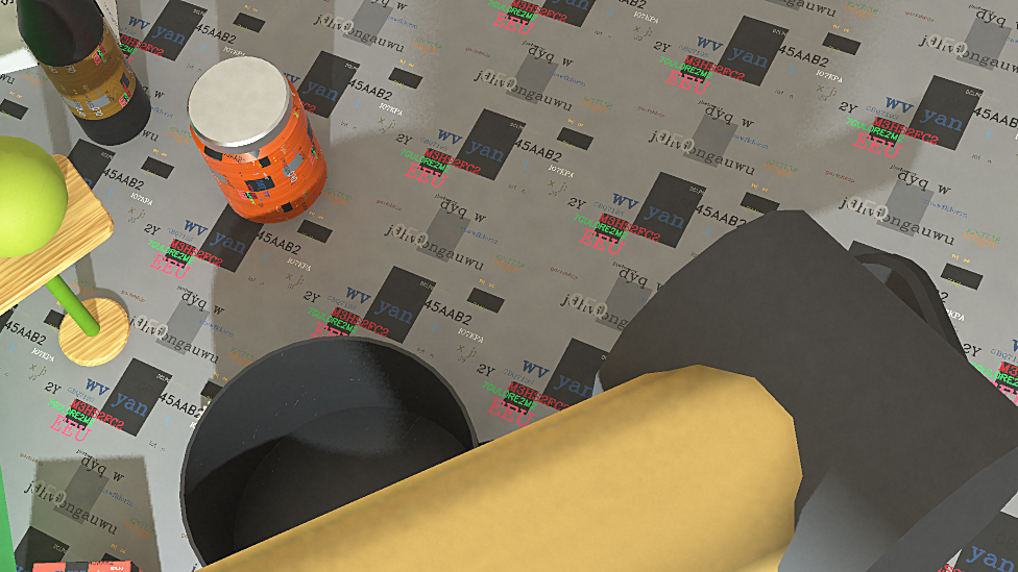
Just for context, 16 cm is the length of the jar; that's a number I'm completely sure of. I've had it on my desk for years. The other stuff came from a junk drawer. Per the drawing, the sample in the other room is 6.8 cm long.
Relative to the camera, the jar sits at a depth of 142 cm.
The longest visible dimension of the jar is 16 cm.
